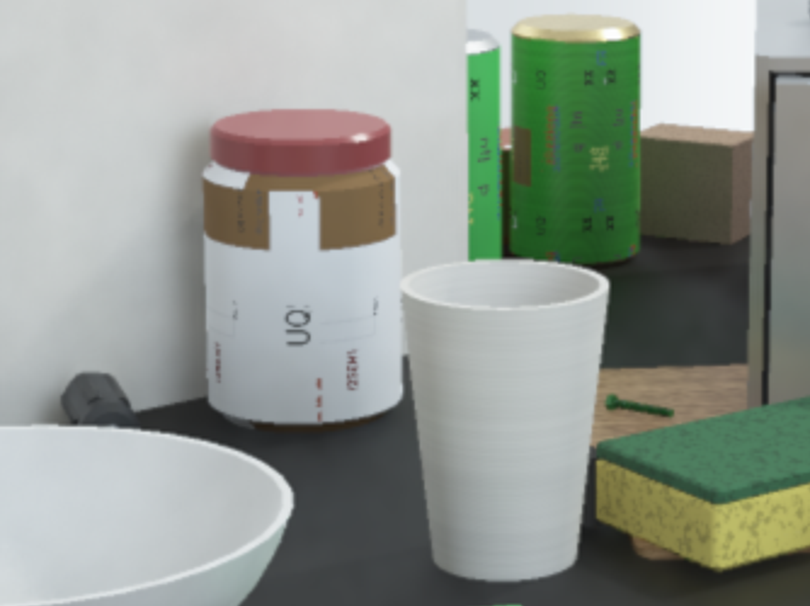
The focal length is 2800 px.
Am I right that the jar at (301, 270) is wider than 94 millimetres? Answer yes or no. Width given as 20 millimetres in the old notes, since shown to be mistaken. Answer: No
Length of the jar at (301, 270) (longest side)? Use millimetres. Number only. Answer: 132
